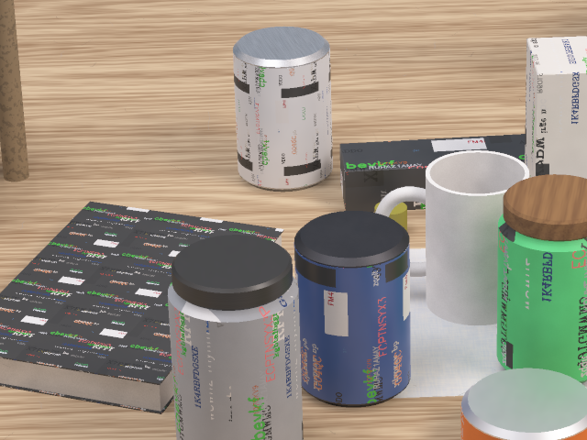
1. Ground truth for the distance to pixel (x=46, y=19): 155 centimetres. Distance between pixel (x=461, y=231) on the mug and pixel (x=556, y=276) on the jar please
8 centimetres.
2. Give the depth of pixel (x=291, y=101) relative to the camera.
129 centimetres.
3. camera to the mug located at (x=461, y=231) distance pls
115 centimetres.
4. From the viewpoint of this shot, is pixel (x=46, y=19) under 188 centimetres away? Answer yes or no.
Yes.
